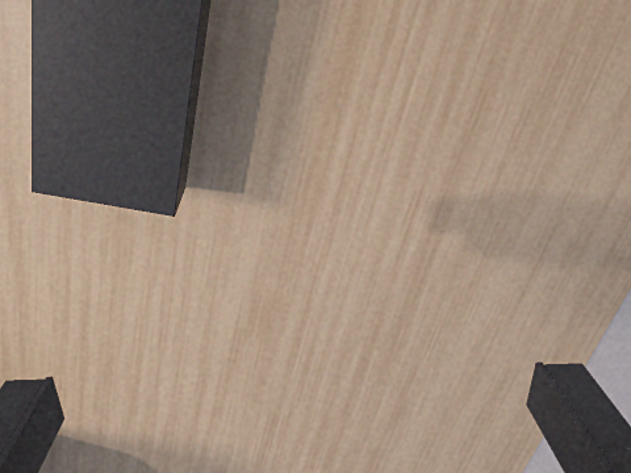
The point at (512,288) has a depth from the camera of 28.4 centimeters.
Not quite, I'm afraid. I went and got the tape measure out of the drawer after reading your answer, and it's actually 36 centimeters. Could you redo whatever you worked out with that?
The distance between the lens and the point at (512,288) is 36 centimeters.
